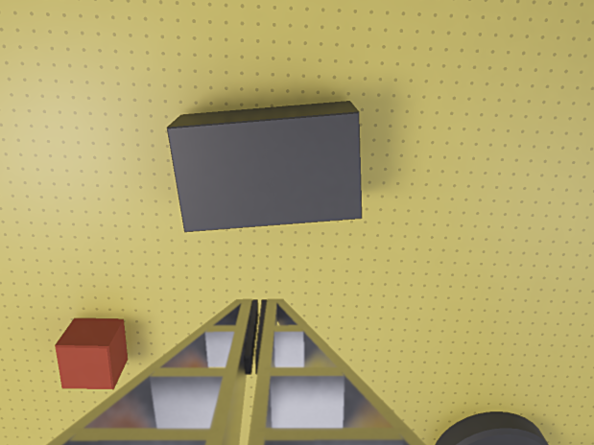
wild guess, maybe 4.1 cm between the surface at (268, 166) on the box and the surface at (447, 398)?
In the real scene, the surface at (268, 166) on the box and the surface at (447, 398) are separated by 23.3 cm, point to point.
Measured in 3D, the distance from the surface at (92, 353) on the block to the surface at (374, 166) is 21.2 cm.
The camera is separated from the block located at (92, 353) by 31.8 cm.
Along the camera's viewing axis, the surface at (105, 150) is 30.4 cm out.
